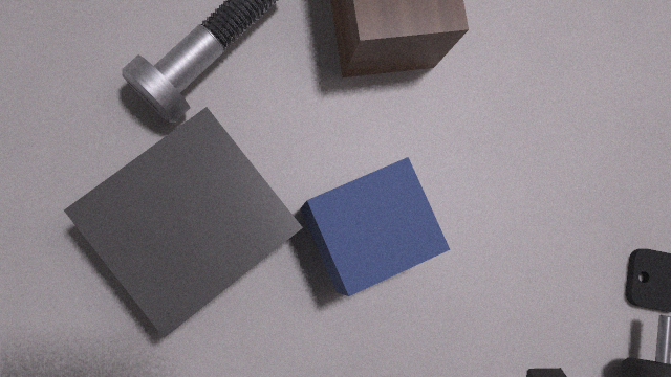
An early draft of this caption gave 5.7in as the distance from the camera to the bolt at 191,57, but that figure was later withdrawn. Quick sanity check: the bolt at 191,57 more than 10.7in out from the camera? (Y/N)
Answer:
N
